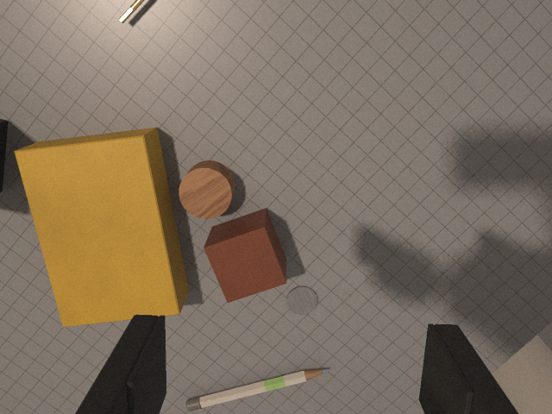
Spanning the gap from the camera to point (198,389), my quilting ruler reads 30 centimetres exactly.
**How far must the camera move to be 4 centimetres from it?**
26 centimetres

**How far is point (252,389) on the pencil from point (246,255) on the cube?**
9.4 centimetres

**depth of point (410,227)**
27 centimetres

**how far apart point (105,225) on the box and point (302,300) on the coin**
10.9 centimetres

